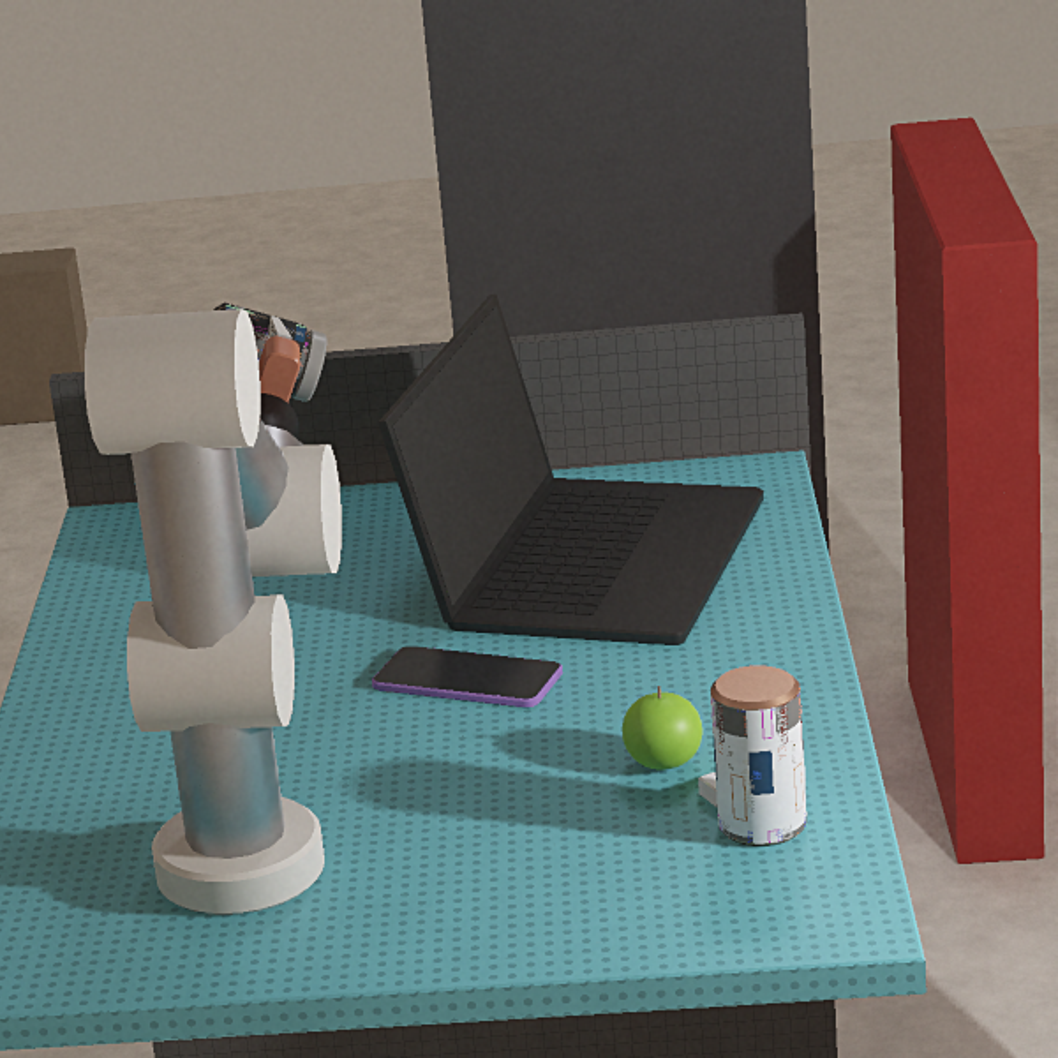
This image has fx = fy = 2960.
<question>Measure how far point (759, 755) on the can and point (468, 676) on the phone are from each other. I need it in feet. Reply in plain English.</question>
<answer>It's about 1.3 ft.</answer>
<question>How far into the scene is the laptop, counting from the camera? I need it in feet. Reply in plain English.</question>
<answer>I'd estimate 9 ft.</answer>
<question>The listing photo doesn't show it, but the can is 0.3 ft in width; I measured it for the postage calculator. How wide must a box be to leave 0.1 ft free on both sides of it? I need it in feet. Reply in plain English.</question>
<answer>That comes to 0.5 ft.</answer>
